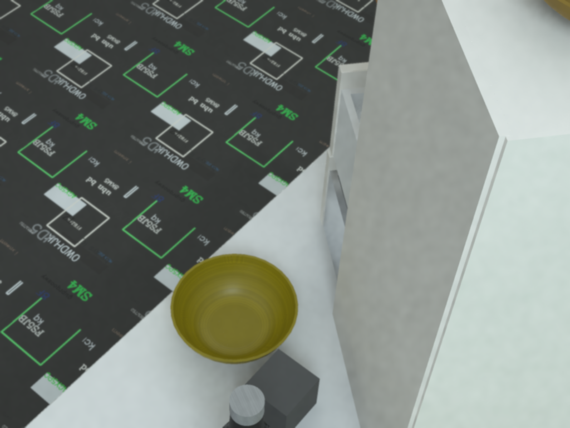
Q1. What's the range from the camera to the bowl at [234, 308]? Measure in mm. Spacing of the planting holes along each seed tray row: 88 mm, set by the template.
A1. 1140

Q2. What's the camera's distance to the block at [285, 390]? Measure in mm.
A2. 1018

